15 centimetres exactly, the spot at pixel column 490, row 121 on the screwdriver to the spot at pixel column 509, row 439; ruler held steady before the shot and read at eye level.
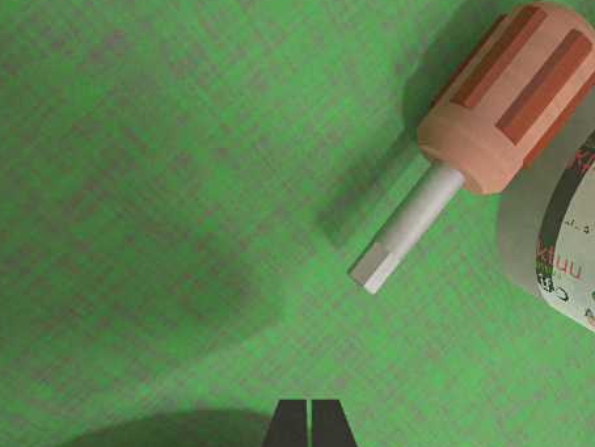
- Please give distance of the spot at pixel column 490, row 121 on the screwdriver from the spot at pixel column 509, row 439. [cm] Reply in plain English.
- It comes to 15 centimetres.
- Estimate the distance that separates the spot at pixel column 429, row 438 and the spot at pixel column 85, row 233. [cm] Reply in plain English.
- I get 13.7 centimetres.
